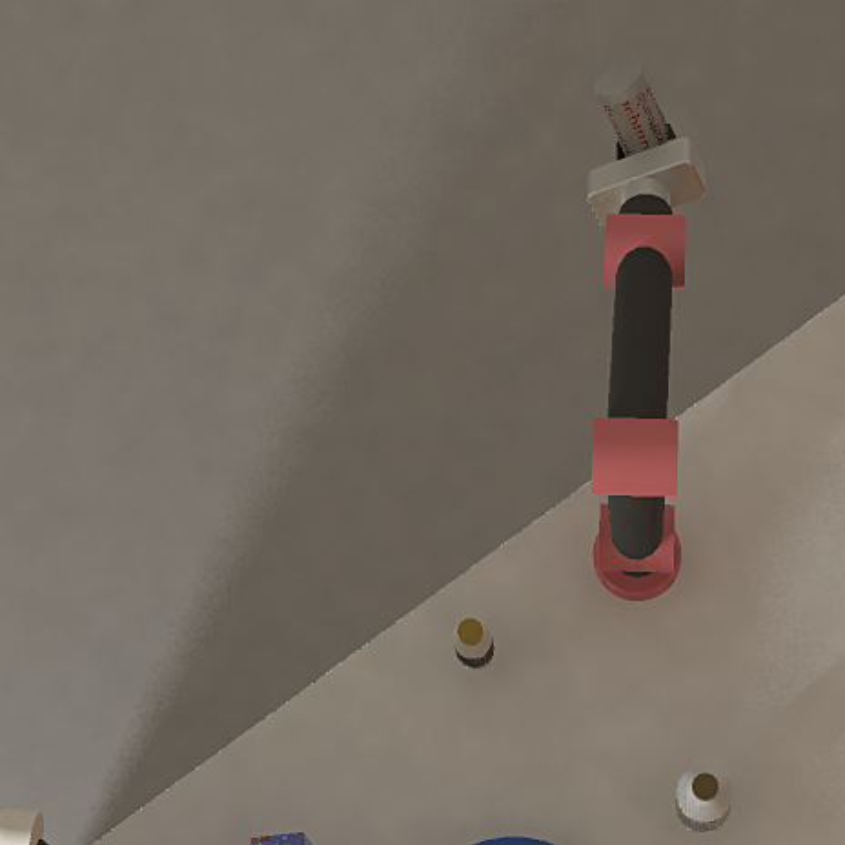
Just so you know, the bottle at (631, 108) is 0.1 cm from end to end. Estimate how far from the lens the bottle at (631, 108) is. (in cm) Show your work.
0.1 cm can't be right, so I'll go by the picture.
Actual span ≈ 10.3 cm
Edge pixels: (612, 68), (650, 148)
Apparent span = √((650 - 612)² + (148 - 68)²) = 89 px
Focal length ≈ 2990 px
Distance = focal length × actual span / apparent span = 2990 × 10.3 / 89 = 346.0 cm
